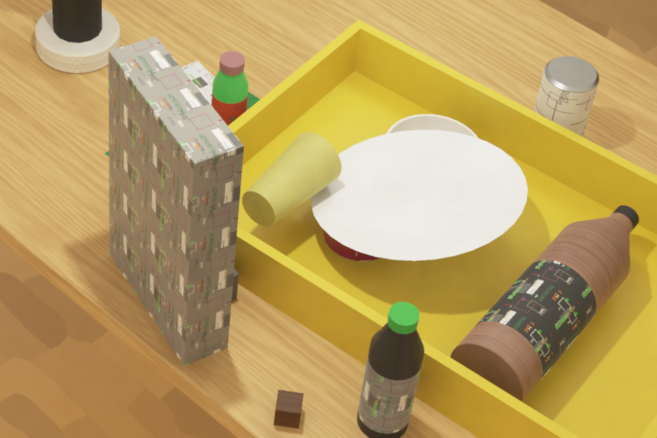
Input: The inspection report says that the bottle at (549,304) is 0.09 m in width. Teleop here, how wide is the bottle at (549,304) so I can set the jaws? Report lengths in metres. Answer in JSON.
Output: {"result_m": 0.09}
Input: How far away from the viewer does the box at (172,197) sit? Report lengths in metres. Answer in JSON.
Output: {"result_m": 1.59}
